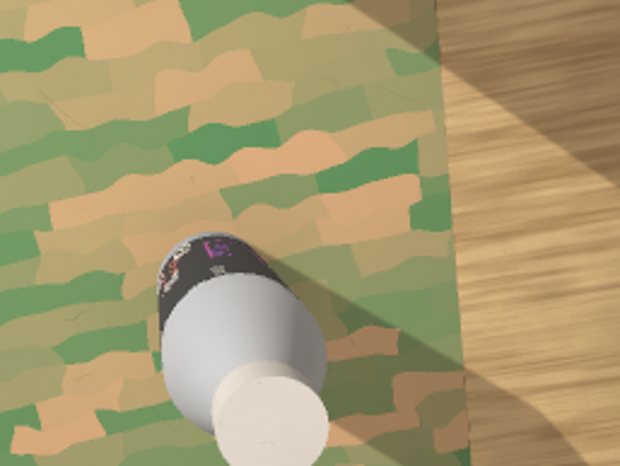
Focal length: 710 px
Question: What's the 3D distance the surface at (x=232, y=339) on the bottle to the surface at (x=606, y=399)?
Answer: 27 cm

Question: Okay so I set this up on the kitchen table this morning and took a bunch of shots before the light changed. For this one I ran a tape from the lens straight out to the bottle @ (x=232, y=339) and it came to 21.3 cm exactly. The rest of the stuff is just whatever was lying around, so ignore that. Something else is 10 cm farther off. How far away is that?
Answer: 31.3 cm

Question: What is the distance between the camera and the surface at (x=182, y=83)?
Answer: 34.2 cm

